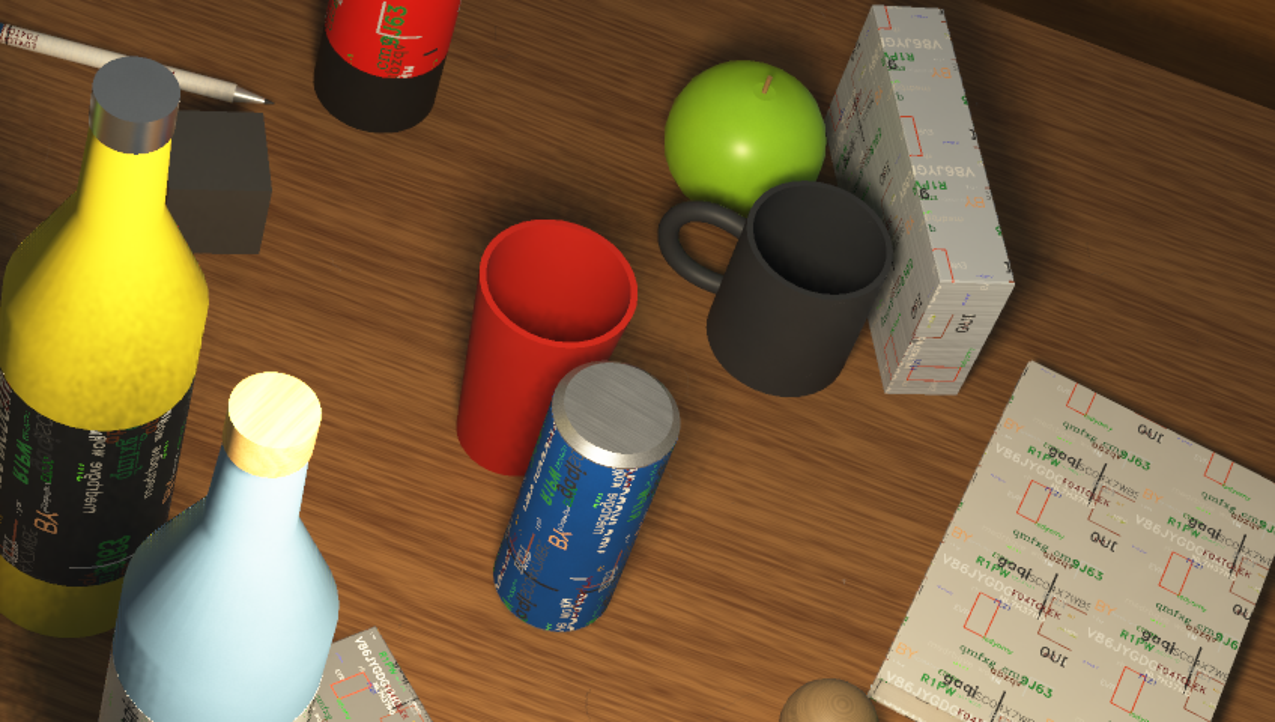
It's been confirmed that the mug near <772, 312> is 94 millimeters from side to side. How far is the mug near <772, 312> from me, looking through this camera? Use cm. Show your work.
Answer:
Physical span: about 9.4 cm (from the question)
Edge pixels: (707, 318), (884, 226)
Span in the image = sqrt((884 - 707)^2 + (318 - 226)^2) = 199 px
Focal length: about 3050 px
Depth = focal length * physical span / span in the image = 3050 * 9.4 / 199 = 144.1 cm
